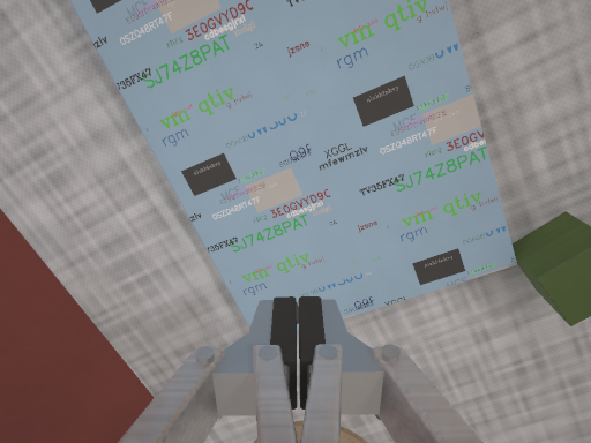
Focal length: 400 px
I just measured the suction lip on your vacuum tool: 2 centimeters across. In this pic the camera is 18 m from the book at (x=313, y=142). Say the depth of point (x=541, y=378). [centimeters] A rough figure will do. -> 24 centimeters
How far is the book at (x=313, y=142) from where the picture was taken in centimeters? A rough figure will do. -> 18 m can't be right. It looks like about 18 centimeters.
